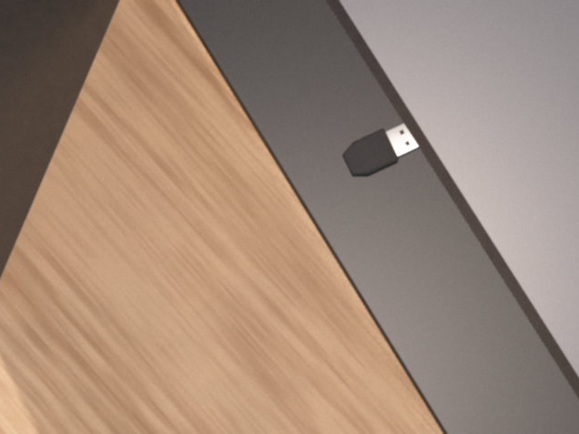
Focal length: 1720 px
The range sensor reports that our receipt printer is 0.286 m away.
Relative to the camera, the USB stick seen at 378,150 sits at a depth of 0.718 m.
